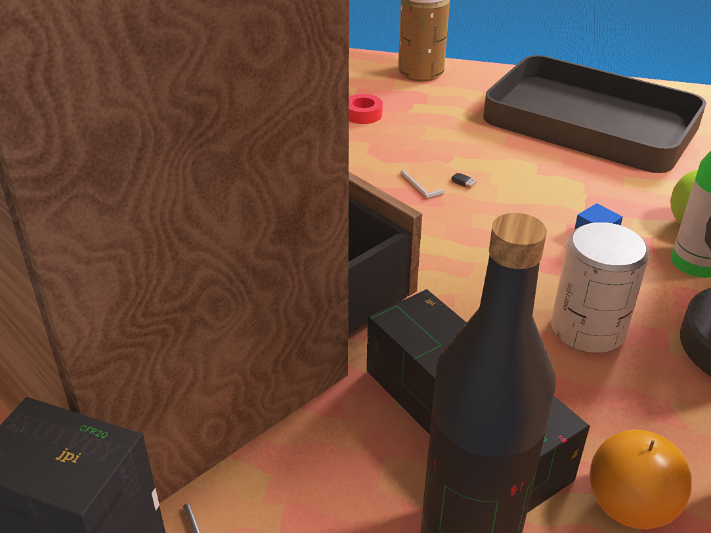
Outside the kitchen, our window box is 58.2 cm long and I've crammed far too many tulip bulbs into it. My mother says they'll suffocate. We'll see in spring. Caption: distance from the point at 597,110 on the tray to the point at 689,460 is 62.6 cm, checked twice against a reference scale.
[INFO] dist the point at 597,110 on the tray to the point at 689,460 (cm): 62.6
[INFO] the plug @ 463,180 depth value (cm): 103.9
